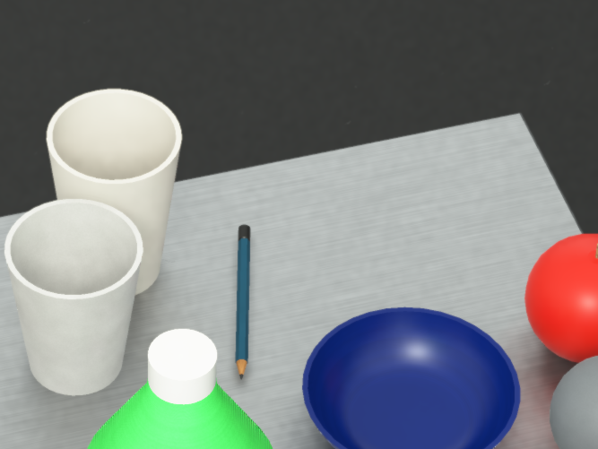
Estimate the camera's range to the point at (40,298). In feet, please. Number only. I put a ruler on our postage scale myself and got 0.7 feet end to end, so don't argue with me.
5.7
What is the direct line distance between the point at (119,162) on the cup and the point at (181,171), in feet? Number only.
4.5
